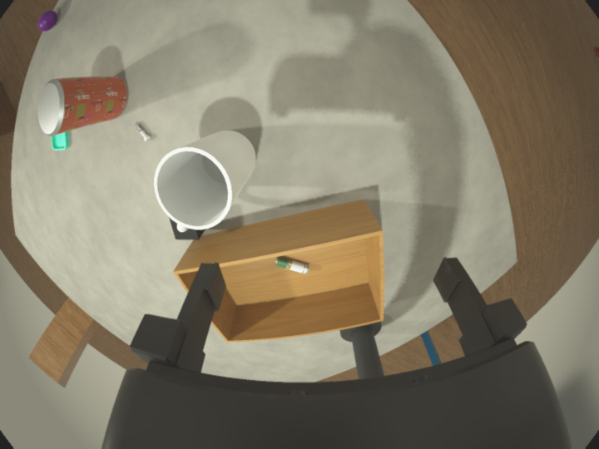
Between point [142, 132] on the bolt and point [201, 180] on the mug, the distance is 12cm.
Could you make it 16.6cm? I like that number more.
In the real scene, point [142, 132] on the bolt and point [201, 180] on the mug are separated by 12cm, point to point.
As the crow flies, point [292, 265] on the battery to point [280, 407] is 29.7cm.
